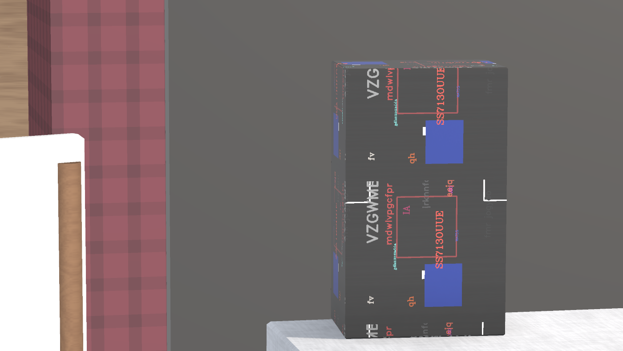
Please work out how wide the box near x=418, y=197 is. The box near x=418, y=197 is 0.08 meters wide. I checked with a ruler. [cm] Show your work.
Actual span = 8.0 cm (your figure)
No estimate is needed, so the answer is 8.0 cm.
